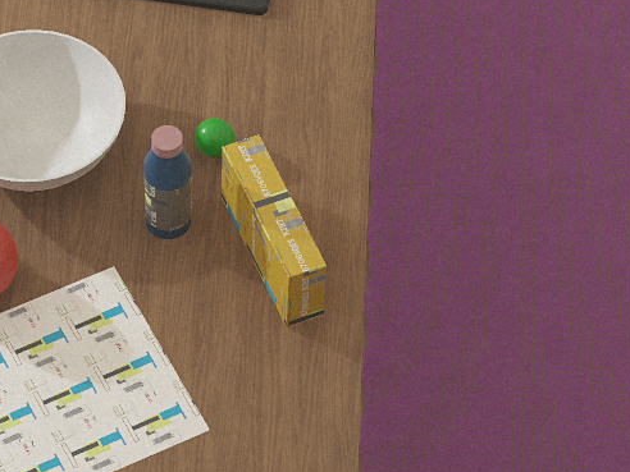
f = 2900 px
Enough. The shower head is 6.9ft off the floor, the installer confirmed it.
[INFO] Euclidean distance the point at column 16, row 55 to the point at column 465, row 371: 3.1ft
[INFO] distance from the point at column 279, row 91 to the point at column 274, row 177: 0.6ft
